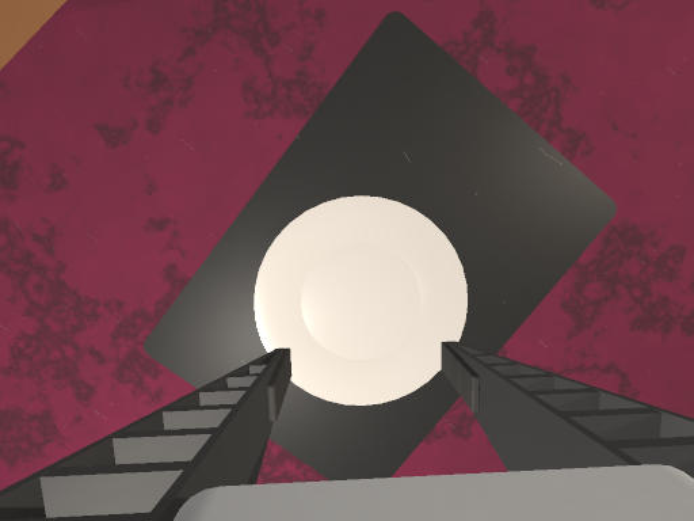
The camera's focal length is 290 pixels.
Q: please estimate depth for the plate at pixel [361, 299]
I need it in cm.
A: Estimated at 37.2 centimetres.
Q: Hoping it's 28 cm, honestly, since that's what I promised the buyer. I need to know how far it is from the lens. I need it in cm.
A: The plate at pixel [361, 299] sits about 37.2 centimetres away.
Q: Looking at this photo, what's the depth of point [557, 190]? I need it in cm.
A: 36.7 centimetres or so.
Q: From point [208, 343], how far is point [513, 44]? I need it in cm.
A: Roughly 53.6 centimetres in a straight line.
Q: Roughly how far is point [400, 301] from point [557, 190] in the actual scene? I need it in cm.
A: That's roughly 24.6 centimetres.
